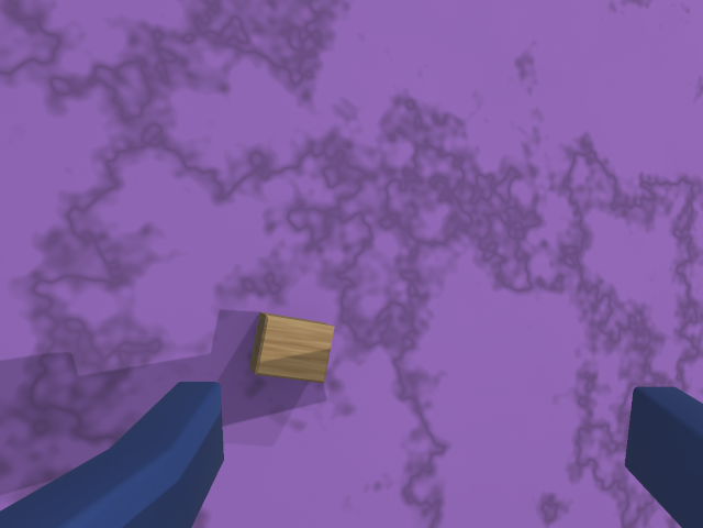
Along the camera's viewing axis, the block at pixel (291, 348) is 133 mm out.
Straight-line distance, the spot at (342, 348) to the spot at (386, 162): 62 mm.
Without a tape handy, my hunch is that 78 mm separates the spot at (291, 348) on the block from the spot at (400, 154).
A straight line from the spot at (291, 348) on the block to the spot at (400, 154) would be 73 mm long.
